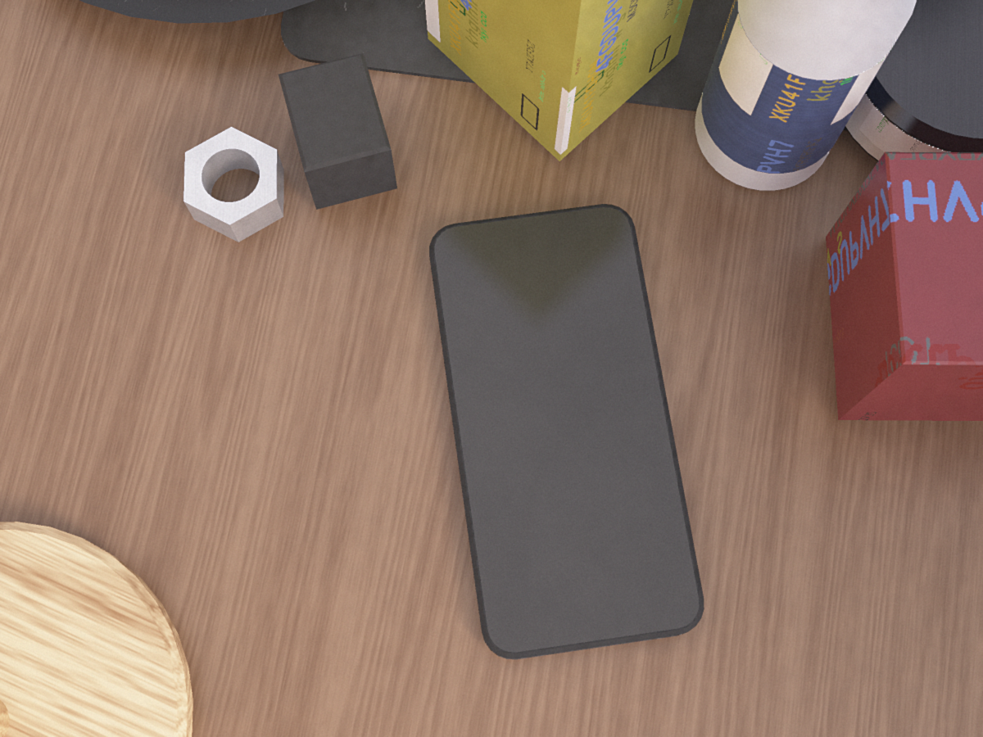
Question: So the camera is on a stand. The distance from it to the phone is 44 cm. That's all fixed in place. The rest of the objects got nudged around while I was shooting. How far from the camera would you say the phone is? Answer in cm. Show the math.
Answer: Distance ≈ 44.0 cm, as given
So the depth is 44.0 cm.
